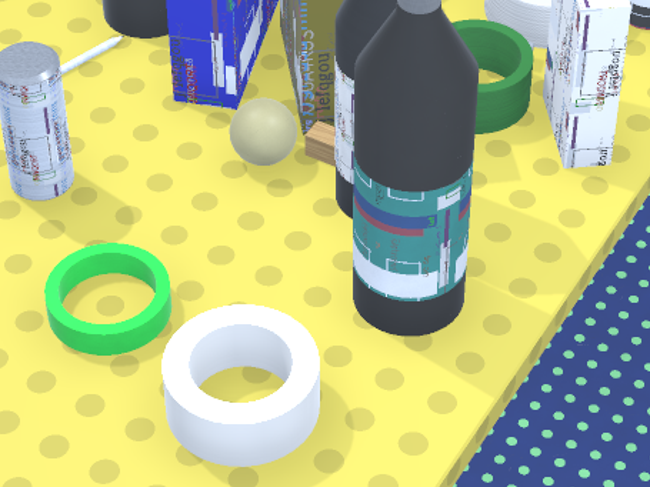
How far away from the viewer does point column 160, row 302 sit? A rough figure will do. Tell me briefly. Around 1.5 m.
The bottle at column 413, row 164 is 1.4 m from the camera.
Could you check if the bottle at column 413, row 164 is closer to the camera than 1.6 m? yes
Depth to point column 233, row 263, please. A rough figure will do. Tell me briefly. The depth is 1.6 m.
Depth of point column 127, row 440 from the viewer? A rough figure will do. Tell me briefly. It's 1.5 m away.
